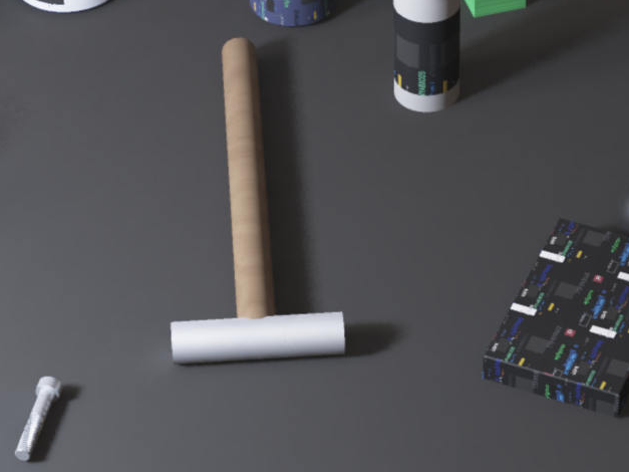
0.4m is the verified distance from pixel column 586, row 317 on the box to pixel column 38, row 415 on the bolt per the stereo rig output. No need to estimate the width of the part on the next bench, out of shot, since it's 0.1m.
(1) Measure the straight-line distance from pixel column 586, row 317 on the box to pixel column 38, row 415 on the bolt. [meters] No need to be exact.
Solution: 0.4
